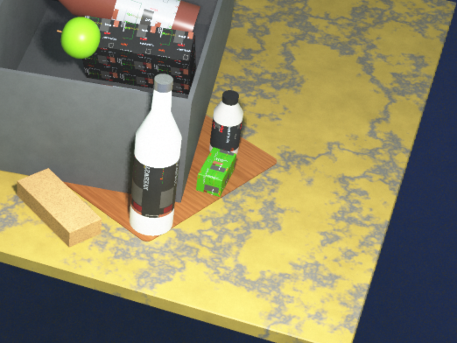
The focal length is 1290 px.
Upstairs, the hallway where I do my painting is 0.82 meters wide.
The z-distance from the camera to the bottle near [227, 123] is 2.35 meters.
